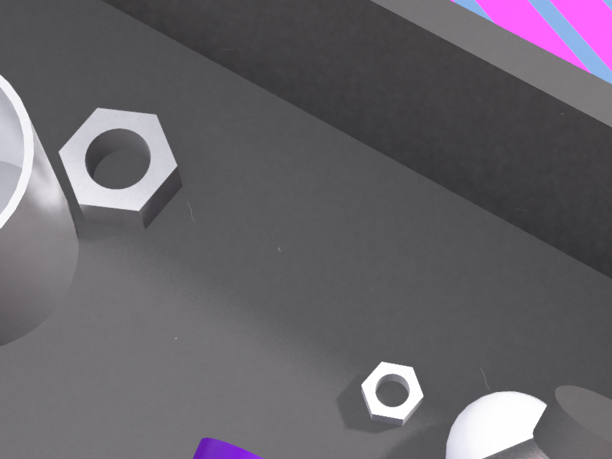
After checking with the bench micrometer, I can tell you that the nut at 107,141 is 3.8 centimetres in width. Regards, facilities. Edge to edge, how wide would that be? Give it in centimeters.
3.8
